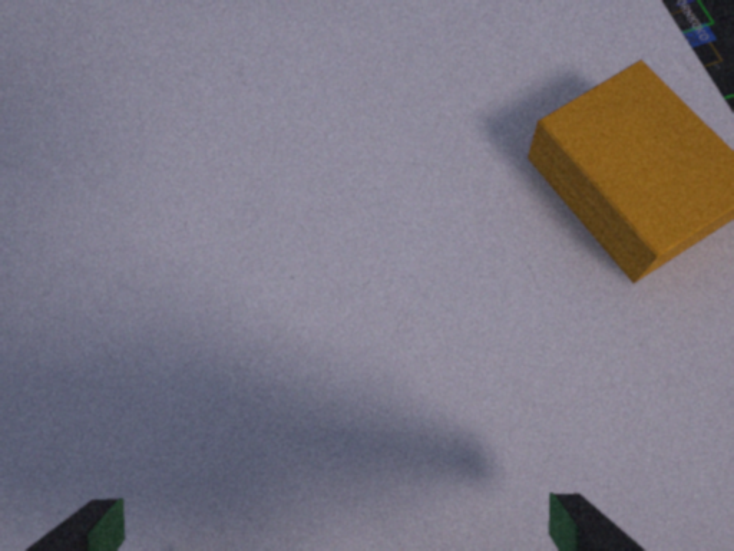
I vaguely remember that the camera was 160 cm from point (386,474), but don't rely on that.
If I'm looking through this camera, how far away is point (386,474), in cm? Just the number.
15.7
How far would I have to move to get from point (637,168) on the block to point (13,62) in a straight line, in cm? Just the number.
20.1
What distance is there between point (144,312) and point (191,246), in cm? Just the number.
2.3
